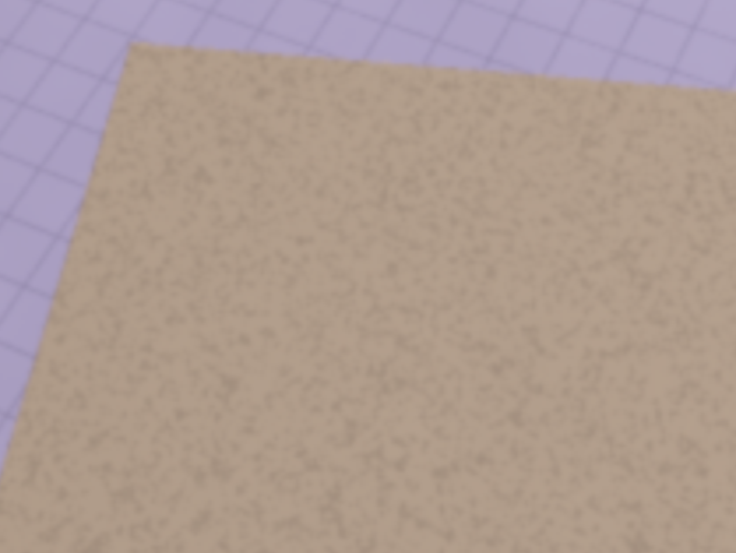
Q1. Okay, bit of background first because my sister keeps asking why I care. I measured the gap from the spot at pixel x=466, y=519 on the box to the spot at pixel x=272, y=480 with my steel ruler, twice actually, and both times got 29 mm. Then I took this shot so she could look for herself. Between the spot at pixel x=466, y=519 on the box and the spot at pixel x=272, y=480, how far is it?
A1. 29 mm.

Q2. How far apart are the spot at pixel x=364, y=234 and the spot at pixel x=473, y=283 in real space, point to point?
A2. 20 mm.

